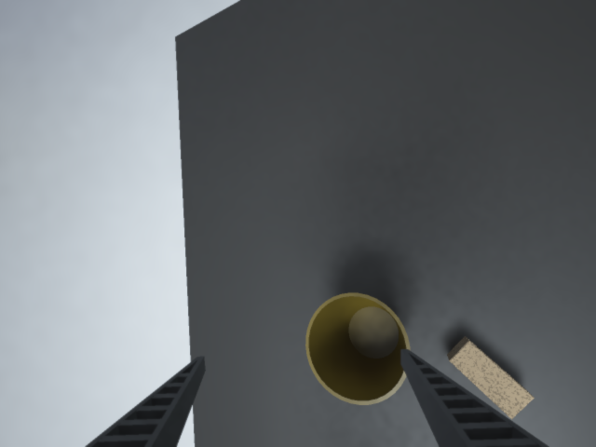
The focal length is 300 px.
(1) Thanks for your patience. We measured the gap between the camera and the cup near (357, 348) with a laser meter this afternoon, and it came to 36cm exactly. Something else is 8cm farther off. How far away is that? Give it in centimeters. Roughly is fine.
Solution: 44cm.
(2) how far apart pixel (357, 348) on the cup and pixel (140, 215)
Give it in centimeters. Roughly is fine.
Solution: 169cm.
